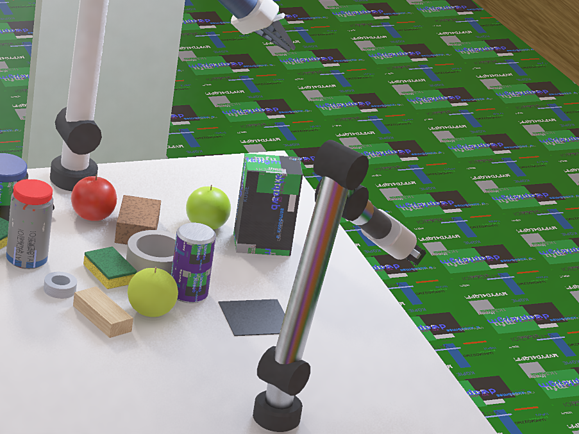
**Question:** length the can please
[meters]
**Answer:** 0.13 metres

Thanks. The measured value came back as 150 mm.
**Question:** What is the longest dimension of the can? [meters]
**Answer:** 0.15 metres

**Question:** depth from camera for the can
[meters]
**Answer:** 4.64 metres

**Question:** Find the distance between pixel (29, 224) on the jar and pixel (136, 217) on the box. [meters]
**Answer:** 0.26 metres

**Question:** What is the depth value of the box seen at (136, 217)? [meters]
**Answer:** 4.85 metres

